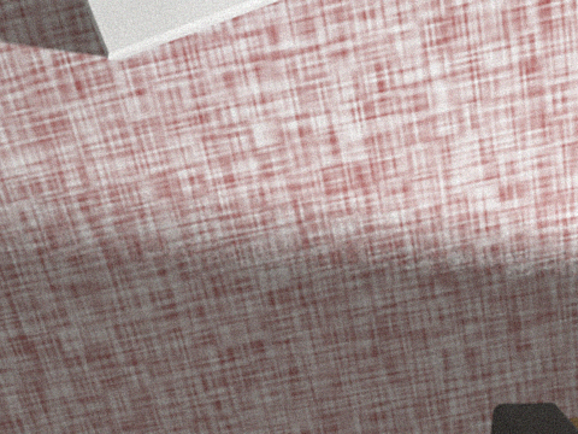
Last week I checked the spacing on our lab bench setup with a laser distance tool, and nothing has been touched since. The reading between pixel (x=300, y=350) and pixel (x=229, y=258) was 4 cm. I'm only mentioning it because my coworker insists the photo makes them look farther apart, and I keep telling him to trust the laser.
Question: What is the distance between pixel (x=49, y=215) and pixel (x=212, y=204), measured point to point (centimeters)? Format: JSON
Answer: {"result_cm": 5.1}

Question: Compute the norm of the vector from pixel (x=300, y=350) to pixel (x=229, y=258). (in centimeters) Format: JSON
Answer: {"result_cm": 4}

